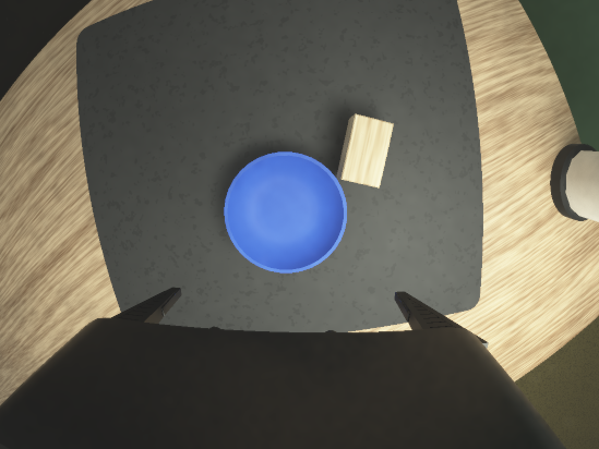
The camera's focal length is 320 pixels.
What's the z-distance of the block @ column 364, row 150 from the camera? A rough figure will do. 24 cm
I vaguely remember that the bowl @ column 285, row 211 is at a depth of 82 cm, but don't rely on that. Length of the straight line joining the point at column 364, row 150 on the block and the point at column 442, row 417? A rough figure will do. 22 cm
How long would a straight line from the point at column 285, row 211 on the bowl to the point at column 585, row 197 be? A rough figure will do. 30 cm
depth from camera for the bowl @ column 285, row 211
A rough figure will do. 29 cm
